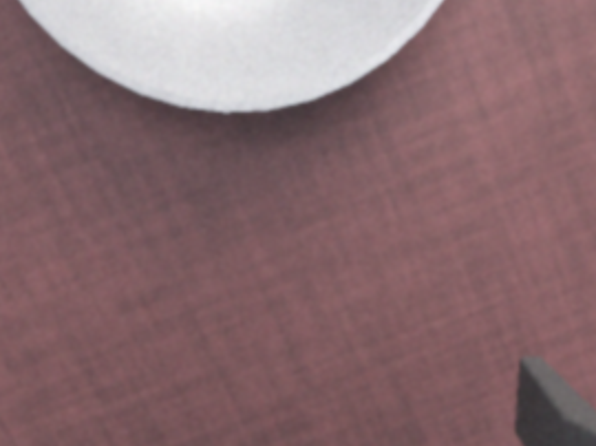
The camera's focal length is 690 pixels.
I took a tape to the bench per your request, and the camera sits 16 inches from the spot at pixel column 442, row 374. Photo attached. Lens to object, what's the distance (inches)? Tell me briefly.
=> The camera sees the spot at pixel column 442, row 374 at a depth of 16 inches.
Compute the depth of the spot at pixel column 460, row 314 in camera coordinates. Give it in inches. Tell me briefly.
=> The distance between the lens and the spot at pixel column 460, row 314 is 15.6 inches.
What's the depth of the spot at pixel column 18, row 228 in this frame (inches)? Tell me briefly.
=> The spot at pixel column 18, row 228 is at a depth of 15.3 inches.
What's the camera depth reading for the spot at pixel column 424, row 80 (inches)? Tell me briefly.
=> The spot at pixel column 424, row 80 has a depth from the camera of 14.4 inches.
